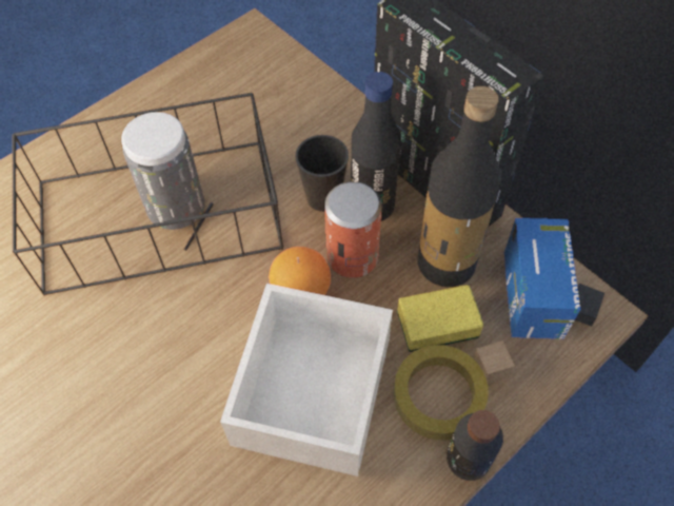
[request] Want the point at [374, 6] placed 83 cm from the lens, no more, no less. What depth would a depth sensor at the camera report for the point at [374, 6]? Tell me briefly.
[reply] 231.5 cm.
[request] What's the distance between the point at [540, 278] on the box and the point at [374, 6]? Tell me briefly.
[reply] My estimate is 164.2 cm.
